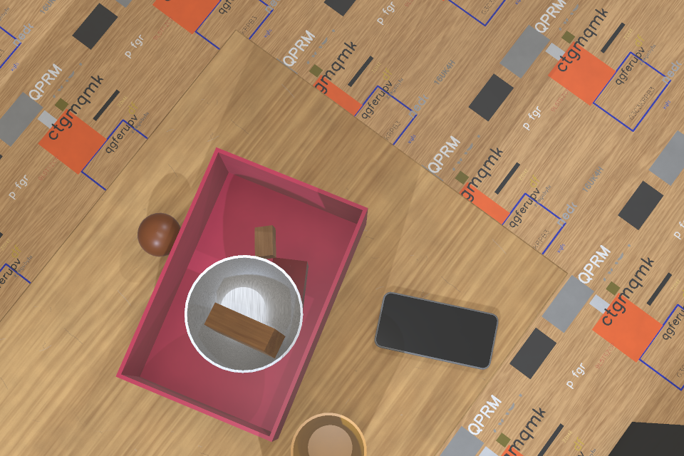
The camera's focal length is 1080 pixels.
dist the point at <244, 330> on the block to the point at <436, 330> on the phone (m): 0.26
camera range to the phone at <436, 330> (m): 1.39
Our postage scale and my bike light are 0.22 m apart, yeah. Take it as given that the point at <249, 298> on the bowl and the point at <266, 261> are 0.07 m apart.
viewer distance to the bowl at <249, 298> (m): 1.34
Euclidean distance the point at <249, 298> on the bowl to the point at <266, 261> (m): 0.07
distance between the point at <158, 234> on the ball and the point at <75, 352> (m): 0.19
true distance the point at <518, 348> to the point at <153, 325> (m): 1.05
